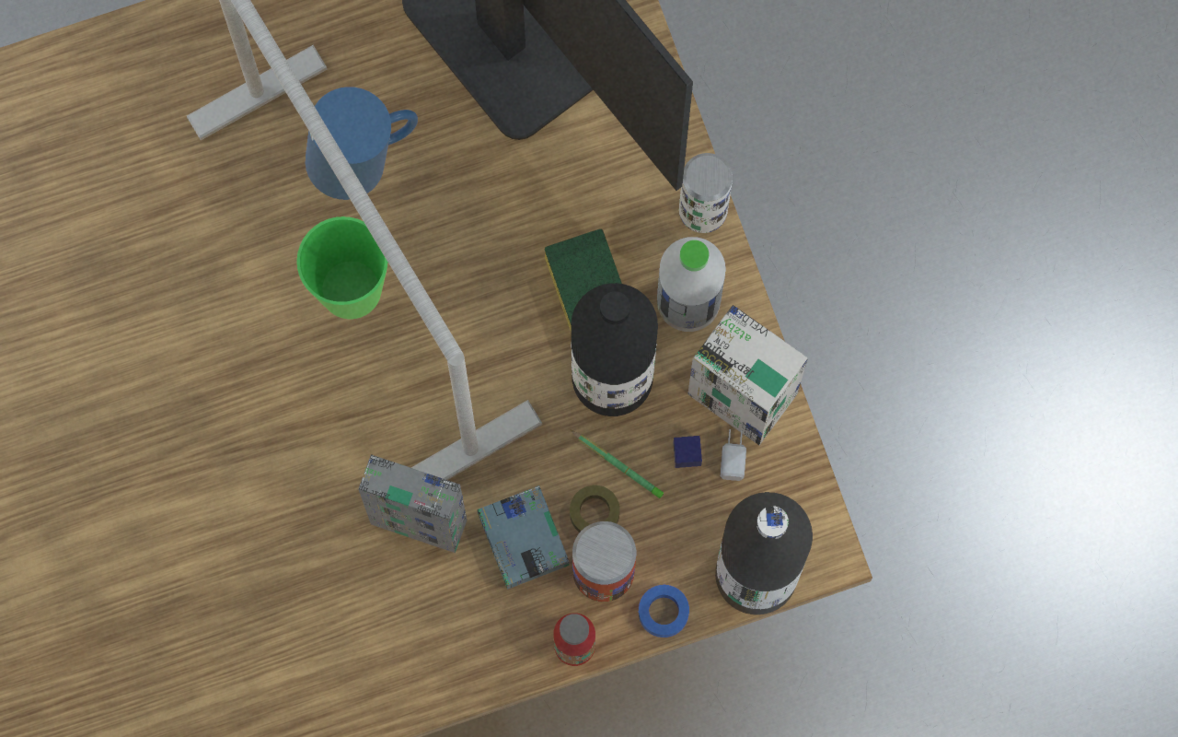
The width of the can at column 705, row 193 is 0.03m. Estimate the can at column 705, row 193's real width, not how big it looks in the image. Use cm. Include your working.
Physical size = 3.0 cm (from the question)
No estimate is needed, so the answer is 3.0 cm.
